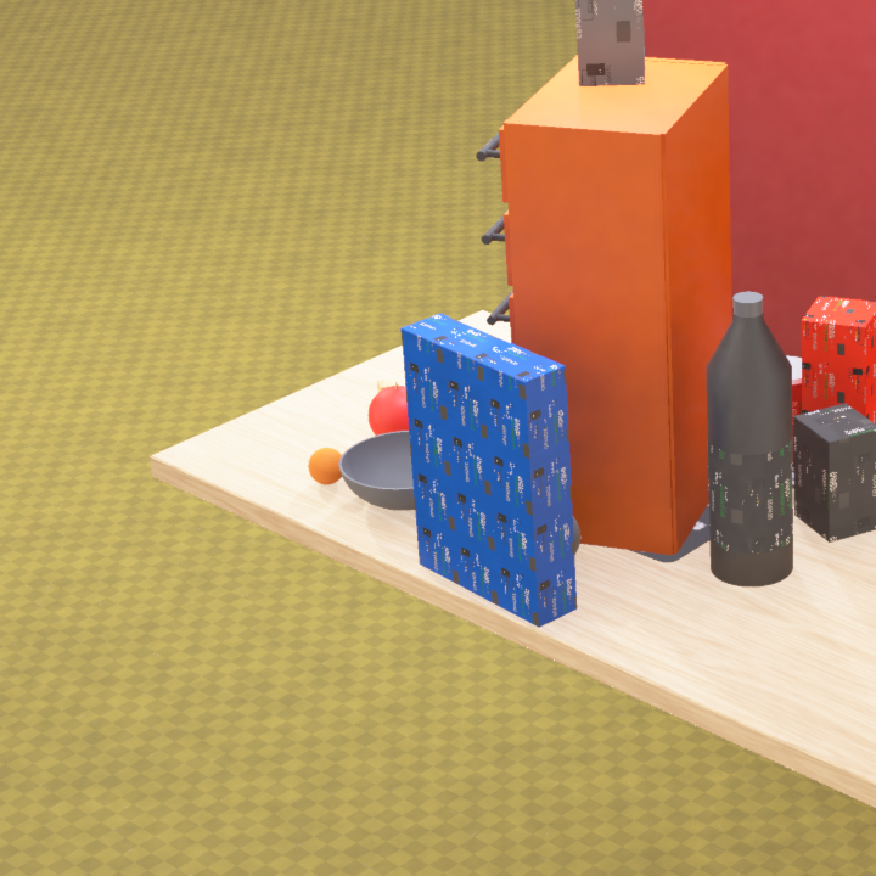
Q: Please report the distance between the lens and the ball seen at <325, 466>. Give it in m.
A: About 2.94 m.
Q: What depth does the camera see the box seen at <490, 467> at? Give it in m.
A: It's about 2.62 m away.
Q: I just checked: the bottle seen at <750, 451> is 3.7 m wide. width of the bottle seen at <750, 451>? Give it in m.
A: Roughly 0.08 m. The 3.7 m figure must have the wrong number or unit.
